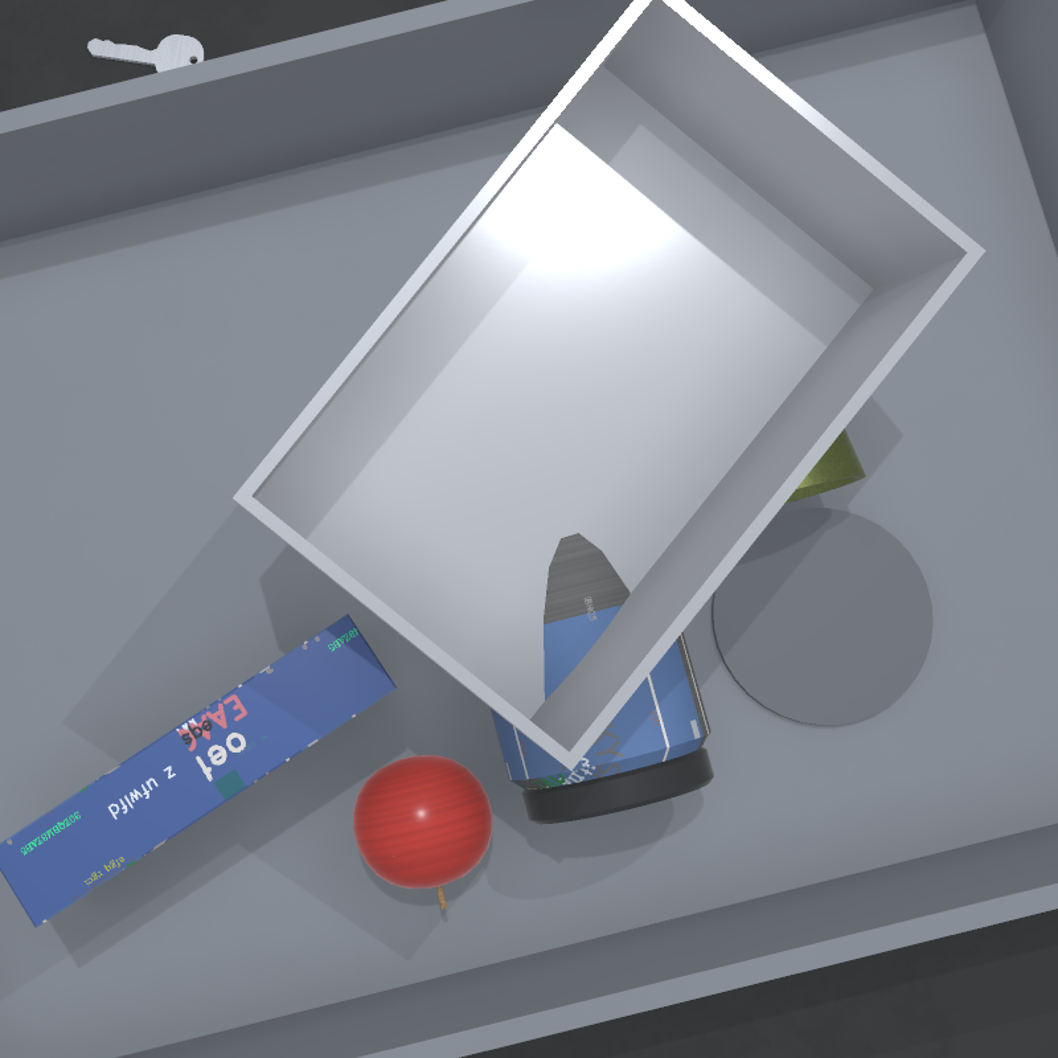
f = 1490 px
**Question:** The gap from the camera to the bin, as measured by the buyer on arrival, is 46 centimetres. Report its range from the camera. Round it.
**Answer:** 46 centimetres

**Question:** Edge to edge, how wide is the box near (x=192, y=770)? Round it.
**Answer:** approx. 3 centimetres

